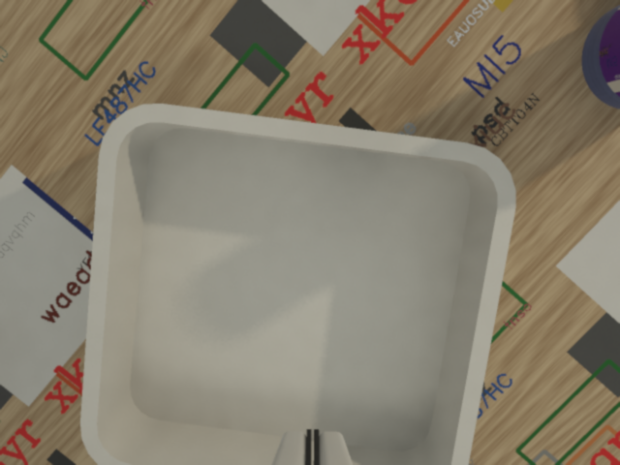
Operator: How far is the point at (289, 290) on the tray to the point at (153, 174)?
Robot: 84 mm
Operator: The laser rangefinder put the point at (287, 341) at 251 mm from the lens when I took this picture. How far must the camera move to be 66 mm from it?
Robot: 185 mm
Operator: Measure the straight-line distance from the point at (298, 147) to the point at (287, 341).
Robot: 93 mm
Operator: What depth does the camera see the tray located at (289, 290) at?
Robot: 247 mm
